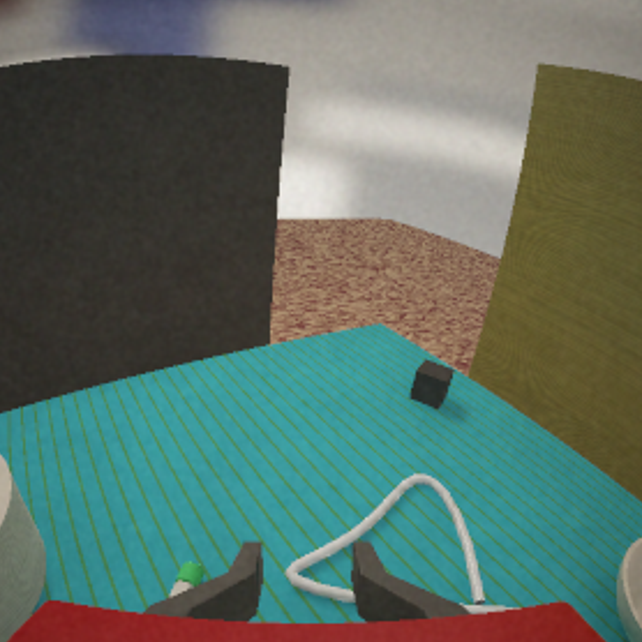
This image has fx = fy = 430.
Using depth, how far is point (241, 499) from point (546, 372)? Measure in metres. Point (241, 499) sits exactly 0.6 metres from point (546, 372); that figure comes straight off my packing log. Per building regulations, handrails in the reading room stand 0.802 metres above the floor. 0.6 metres
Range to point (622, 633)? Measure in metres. approximately 0.175 metres
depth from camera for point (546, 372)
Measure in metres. approximately 0.67 metres
